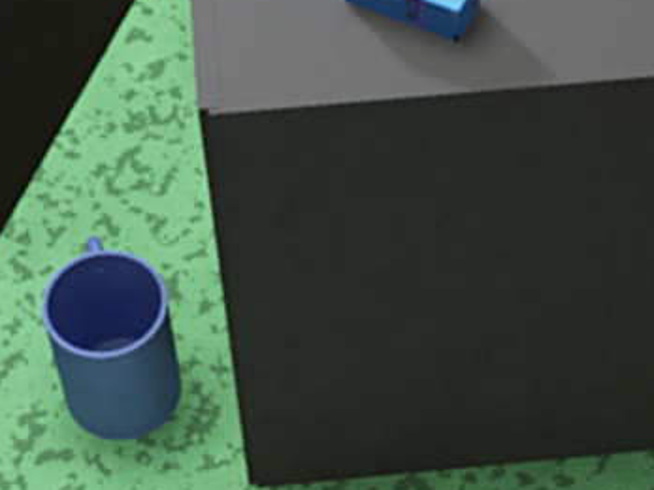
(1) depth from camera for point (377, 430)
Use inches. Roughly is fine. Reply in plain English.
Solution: Roughly 58 inches.
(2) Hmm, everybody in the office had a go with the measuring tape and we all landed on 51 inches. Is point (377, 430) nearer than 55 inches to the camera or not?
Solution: Yes.
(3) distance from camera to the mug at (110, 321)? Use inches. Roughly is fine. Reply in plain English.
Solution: 54 inches from the camera.
